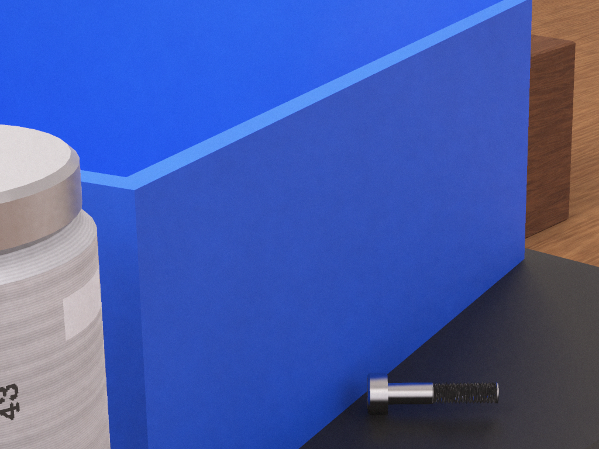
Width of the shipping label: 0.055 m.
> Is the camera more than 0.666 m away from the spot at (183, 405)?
No
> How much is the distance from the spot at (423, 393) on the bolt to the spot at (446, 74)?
0.128 m
